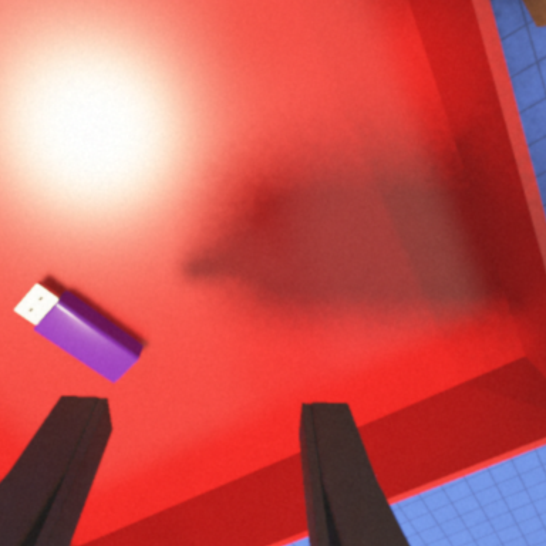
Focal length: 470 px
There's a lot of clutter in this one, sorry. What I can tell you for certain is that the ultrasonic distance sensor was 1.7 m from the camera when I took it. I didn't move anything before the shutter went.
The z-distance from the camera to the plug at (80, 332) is 0.168 m.
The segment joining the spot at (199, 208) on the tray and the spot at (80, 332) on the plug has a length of 0.062 m.
